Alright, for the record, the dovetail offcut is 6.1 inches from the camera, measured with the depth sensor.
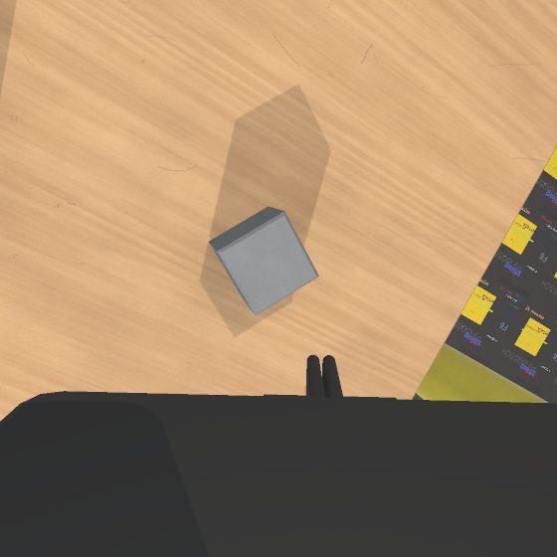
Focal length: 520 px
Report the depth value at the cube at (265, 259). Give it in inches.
~7.7 inches
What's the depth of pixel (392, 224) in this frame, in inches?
~9.3 inches
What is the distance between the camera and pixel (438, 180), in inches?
~9.4 inches
